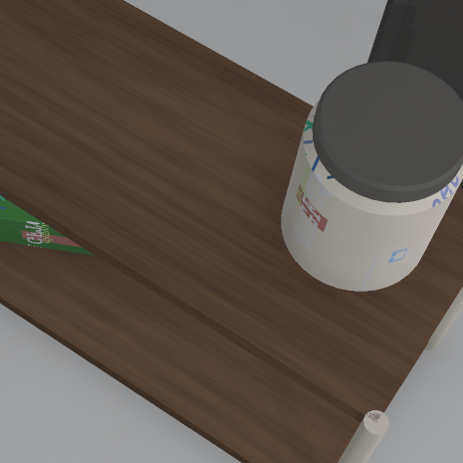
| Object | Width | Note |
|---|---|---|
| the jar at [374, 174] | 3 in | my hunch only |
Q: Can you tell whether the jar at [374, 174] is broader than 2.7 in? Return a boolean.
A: True
